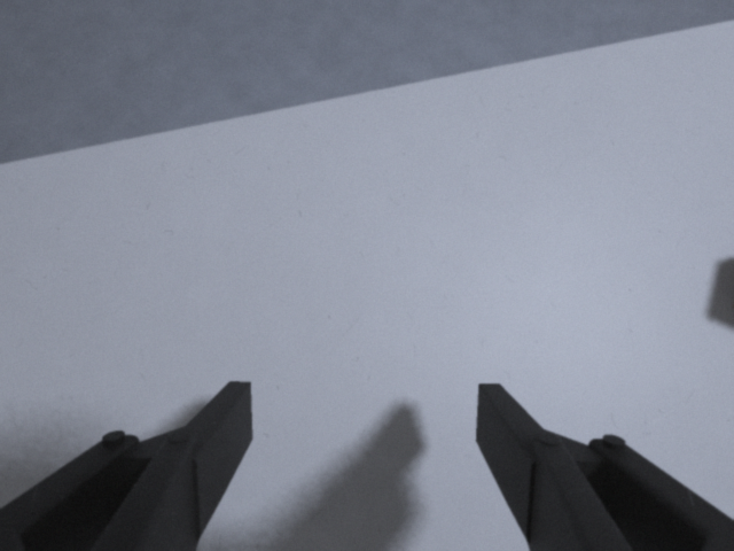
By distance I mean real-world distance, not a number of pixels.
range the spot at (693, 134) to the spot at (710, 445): 15.4 centimeters
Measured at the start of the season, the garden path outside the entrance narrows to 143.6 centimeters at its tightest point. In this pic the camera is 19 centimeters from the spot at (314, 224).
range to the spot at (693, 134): 21.3 centimeters
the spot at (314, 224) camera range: 19 centimeters
